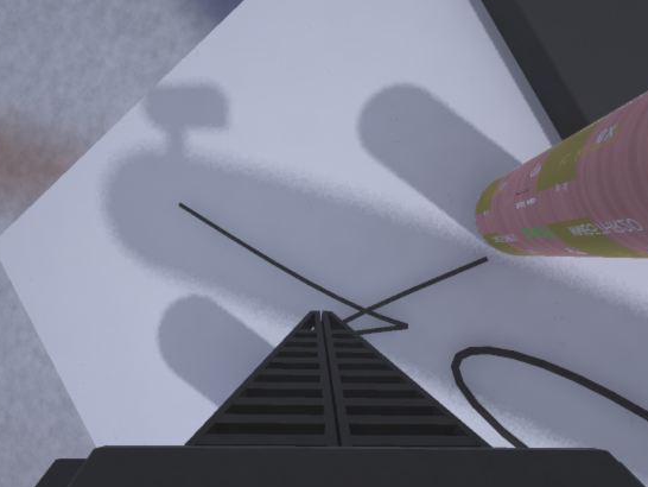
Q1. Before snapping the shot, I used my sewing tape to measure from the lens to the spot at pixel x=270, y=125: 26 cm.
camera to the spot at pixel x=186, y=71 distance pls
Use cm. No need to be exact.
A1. Around 27 cm

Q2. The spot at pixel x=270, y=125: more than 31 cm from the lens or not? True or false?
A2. False

